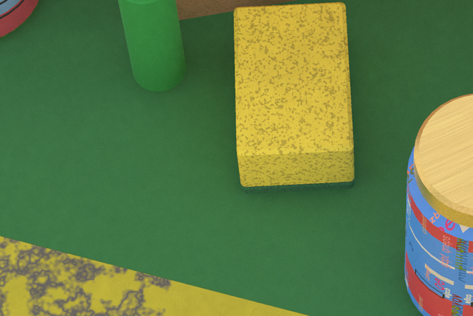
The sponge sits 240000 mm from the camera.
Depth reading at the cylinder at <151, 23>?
About 923 mm.

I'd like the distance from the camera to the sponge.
I think there's been a mix-up: it looks like 926 mm, not 240000 mm.

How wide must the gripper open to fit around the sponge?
Just about 56 mm.

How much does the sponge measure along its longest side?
94 mm, roughly.

